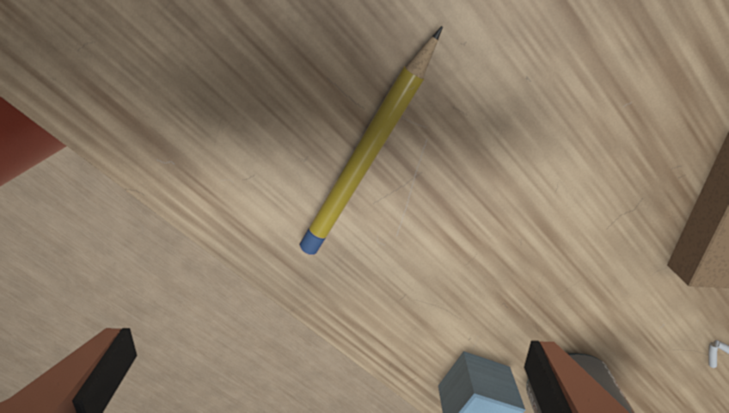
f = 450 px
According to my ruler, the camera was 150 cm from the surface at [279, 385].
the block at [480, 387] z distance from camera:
29.8 cm.
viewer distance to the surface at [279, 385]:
150 cm.
